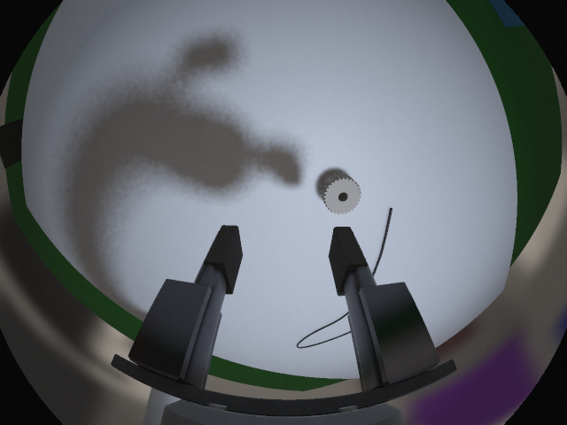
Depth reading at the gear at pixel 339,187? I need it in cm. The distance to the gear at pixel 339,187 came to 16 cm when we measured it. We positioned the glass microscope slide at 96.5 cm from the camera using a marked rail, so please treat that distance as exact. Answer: 16 cm
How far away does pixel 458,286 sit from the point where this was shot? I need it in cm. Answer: 29.4 cm
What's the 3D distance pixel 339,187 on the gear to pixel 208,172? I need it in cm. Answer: 12.3 cm
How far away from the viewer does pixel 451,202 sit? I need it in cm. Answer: 19 cm
